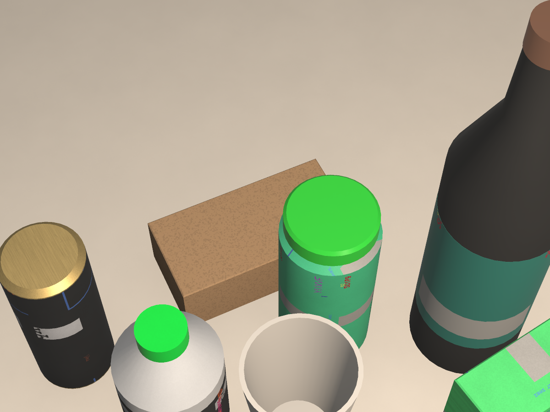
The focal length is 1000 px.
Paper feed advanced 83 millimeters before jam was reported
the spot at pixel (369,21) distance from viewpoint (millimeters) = 878
